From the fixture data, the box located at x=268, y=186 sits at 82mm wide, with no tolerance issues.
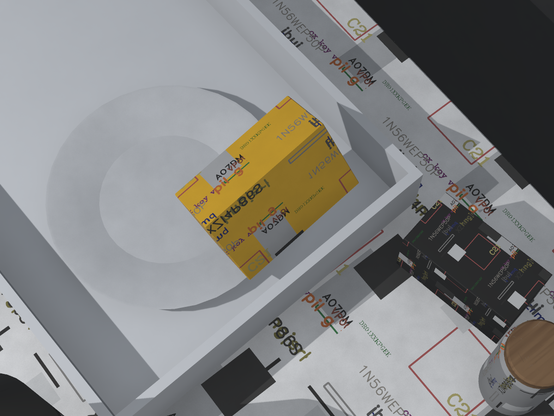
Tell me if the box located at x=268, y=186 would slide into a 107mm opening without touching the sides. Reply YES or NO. YES
